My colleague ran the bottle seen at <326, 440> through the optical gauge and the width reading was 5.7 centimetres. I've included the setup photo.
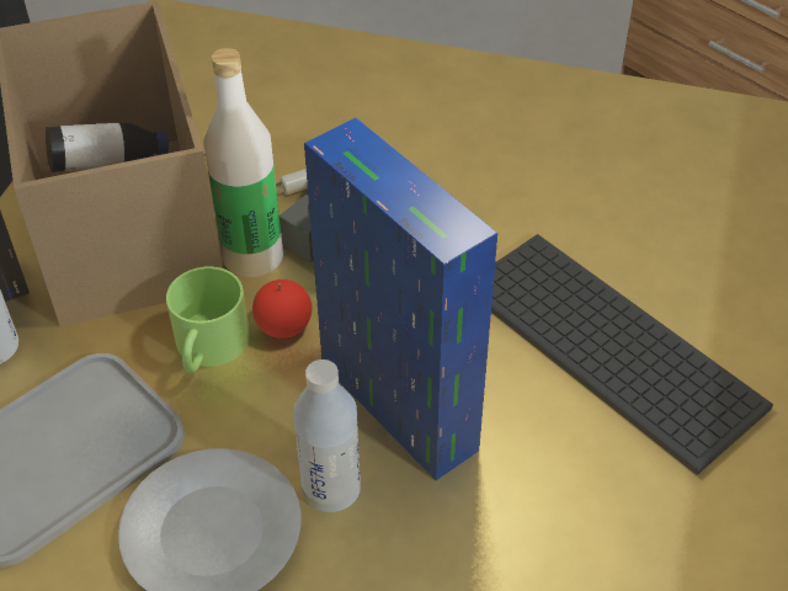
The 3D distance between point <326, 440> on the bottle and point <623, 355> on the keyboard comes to 37.7 centimetres.
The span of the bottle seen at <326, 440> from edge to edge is 5.7 centimetres.
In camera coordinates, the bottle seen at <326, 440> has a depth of 105.7 centimetres.
